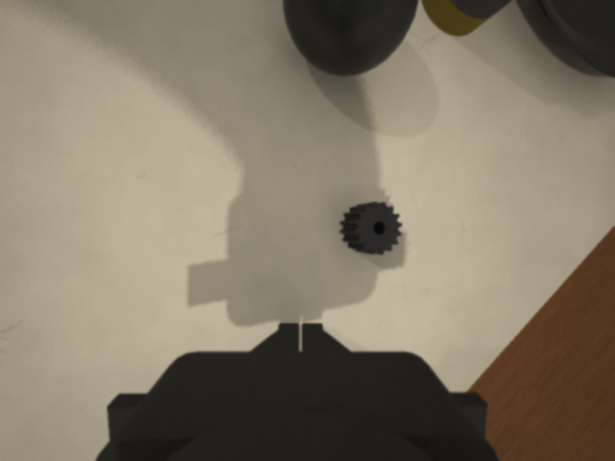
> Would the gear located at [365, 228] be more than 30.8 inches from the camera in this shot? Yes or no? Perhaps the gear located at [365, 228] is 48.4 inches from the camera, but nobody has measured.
no
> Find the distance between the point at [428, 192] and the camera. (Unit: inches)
6.5 inches
